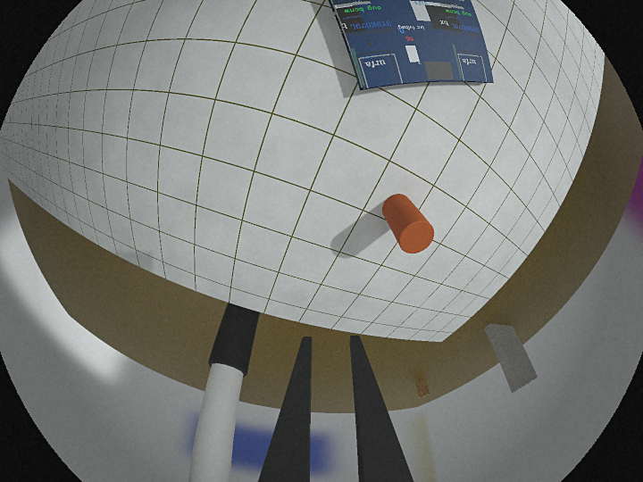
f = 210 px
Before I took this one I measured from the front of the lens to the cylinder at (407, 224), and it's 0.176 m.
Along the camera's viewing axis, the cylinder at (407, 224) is 0.176 m out.
